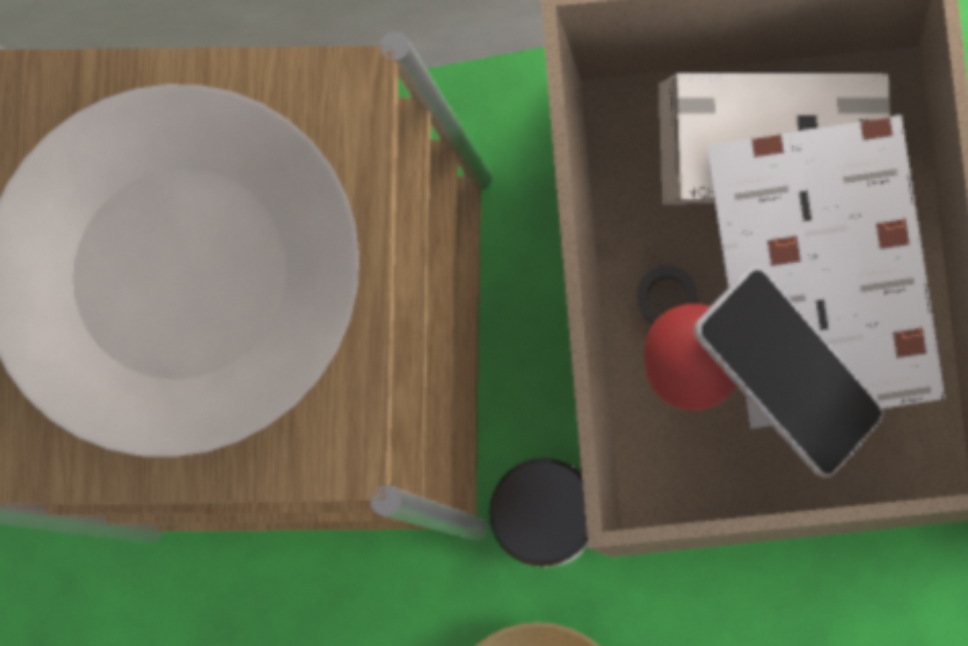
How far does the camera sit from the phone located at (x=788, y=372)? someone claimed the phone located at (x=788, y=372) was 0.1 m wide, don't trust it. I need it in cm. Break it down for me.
Real size: about 7.1 cm
Edge pixels: (755, 403), (826, 340)
Size in the image = sqrt((826 - 755)^2 + (403 - 340)^2) = 95 px
Focal length: about 2150 px
Distance from the camera = focal length * real size / size in the image = 2150 * 7.1 / 95 = 160.7 cm
